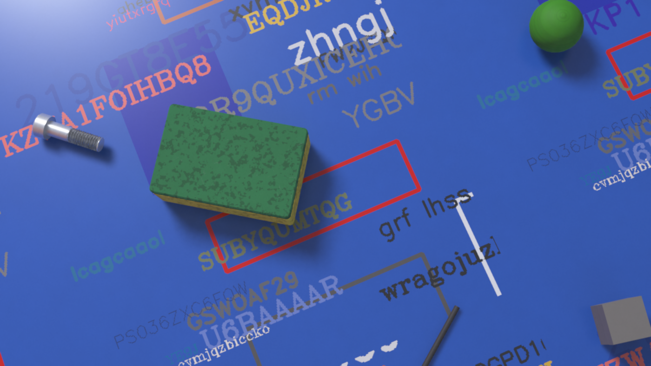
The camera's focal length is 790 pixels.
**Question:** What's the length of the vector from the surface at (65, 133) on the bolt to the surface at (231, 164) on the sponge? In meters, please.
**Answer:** 0.136

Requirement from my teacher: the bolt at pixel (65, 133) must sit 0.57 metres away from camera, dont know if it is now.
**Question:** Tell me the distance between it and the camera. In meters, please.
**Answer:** 0.6

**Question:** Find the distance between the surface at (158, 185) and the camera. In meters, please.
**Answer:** 0.567

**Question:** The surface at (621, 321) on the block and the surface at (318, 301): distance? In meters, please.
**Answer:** 0.212

